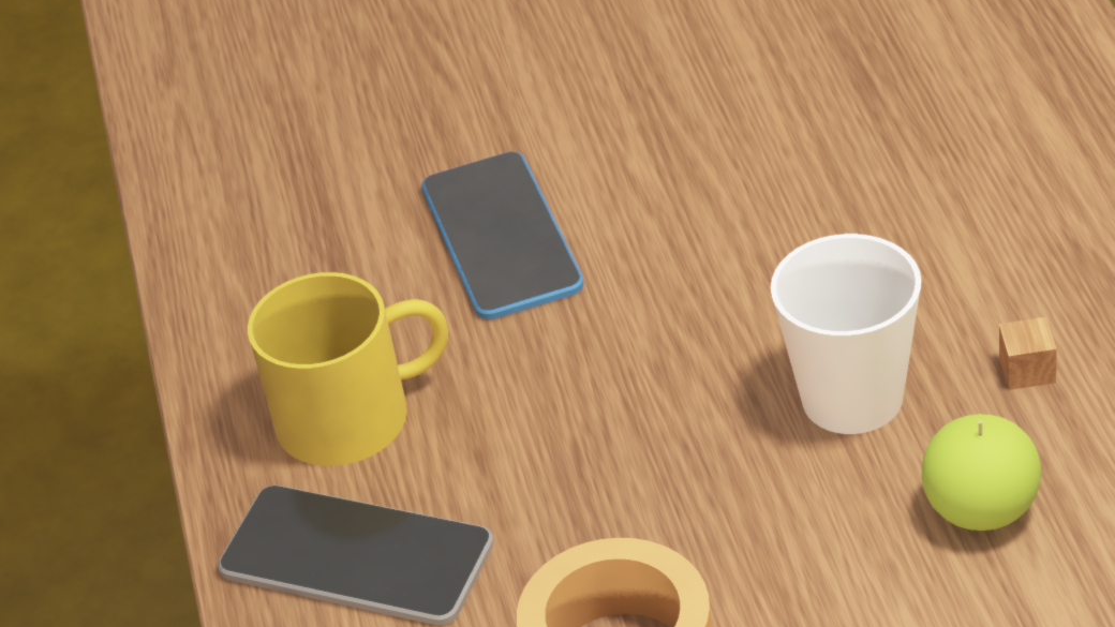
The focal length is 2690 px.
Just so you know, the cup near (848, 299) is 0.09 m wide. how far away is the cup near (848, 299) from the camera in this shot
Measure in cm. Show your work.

Actual size = 9.0 cm (from the question)
Opposite edges: (779, 322), (910, 343)
Size in pixels = sqrt((910 - 779)^2 + (343 - 322)^2) = 133 px
Depth = focal length * actual size / size in pixels = 2690 * 9.0 / 133 = 182.0 cm
